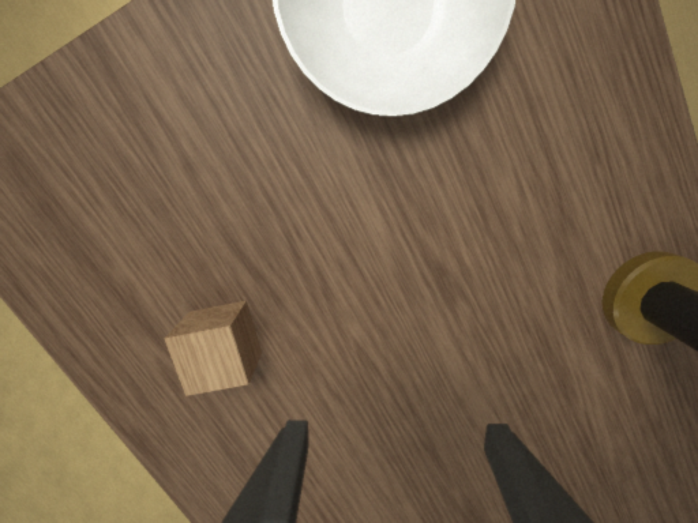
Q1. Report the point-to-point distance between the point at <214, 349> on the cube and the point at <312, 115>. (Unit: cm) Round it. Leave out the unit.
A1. 22

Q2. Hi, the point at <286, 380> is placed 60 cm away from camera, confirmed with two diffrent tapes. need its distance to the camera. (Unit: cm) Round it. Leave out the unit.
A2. 60

